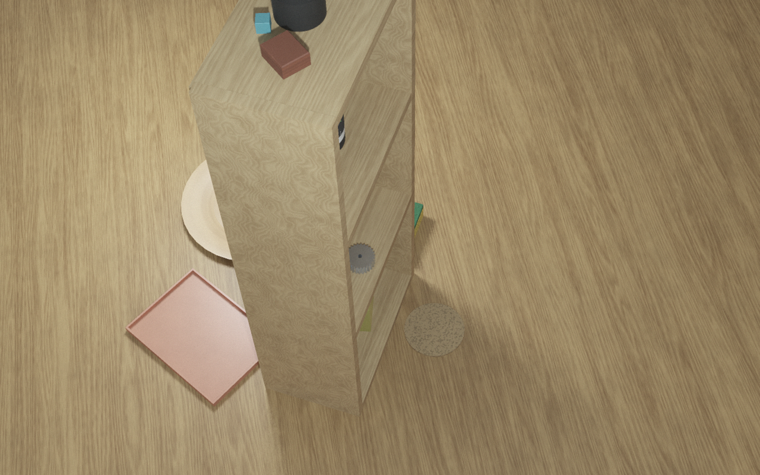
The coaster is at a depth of 176.8cm.
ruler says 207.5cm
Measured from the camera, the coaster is 207.5cm away.
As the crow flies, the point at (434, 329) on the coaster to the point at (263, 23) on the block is 88.5cm.
